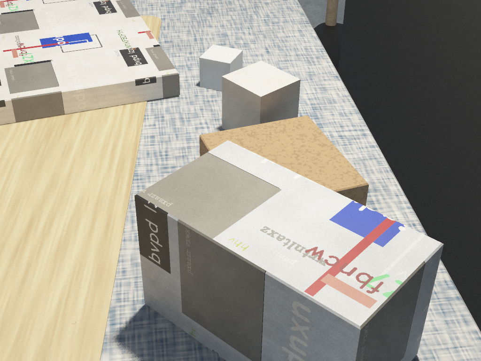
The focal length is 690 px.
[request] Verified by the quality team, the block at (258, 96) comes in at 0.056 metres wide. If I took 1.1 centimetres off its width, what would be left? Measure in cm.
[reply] 4.5 centimetres
